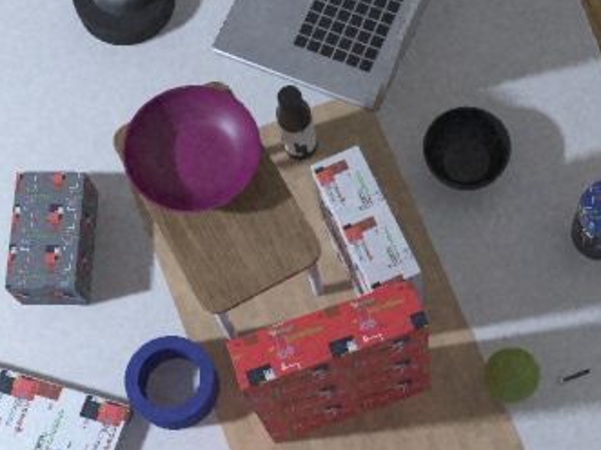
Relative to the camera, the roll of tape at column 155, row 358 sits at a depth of 1.55m.
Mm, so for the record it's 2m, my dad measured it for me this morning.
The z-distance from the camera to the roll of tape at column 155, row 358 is 2m.
